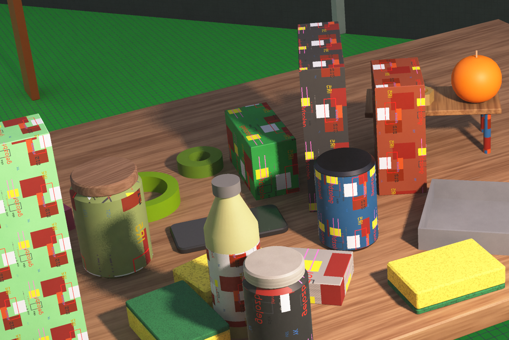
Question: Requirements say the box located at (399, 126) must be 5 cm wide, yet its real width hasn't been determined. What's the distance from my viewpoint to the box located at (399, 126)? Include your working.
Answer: True size ~ 6.6 cm
Edges: (373, 127), (425, 125)
Size in the image = sqrt((425 - 373)**2 + (127 - 125)**2) = 52 px
Focal length ~ 1100 px
Distance = focal length * true size / size in the image = 1100 * 6.6 / 52 = 139.6 cm
